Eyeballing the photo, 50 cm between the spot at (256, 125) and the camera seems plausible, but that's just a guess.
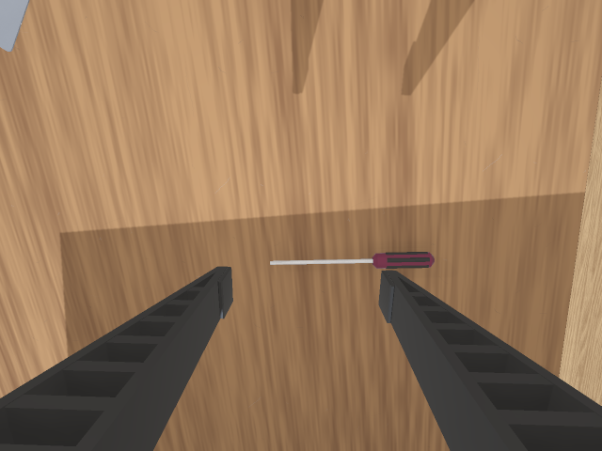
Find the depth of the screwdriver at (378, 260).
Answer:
22.4 cm from the camera.
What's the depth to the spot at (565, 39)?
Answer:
Depth: 19.6 cm.
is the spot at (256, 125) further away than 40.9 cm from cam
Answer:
no
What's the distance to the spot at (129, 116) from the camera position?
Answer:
About 21.6 cm from the camera.
